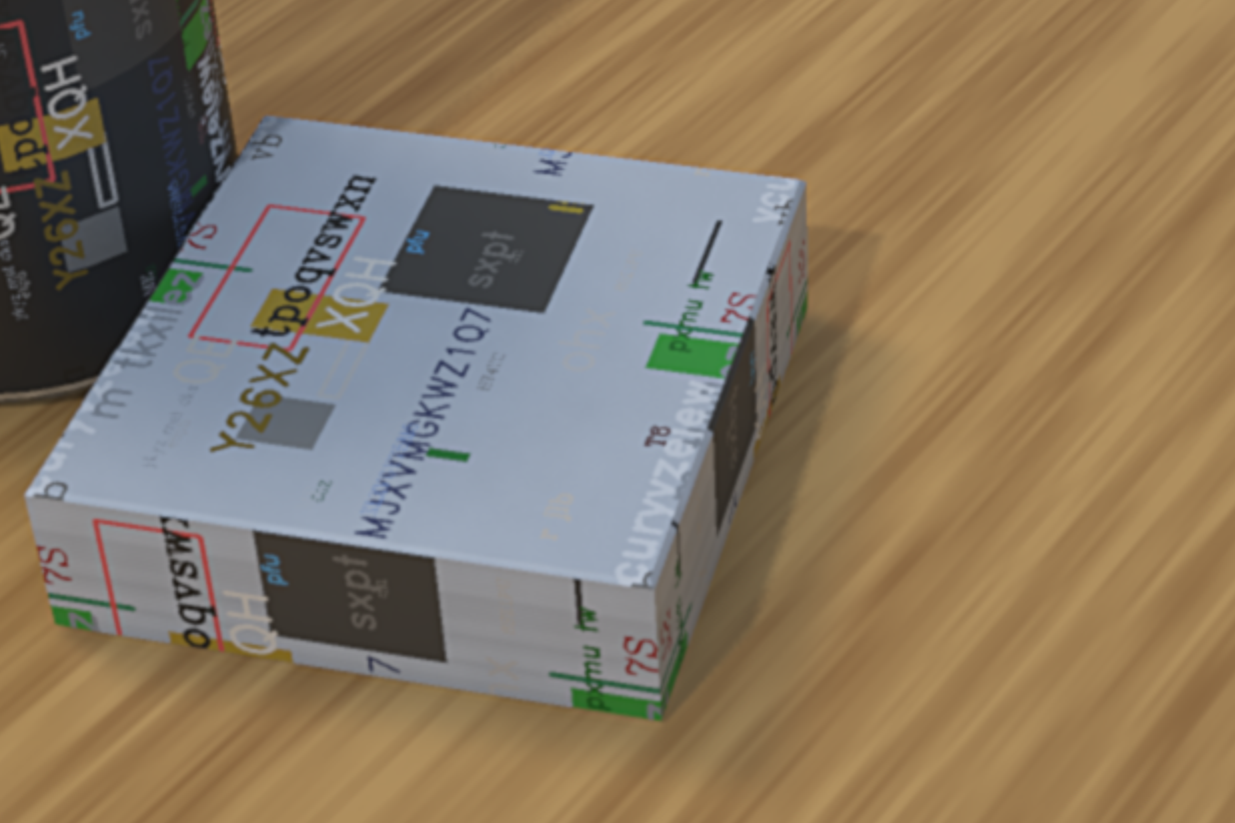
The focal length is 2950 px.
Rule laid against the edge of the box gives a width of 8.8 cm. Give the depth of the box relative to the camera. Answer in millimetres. approx. 389 millimetres
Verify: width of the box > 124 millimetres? no
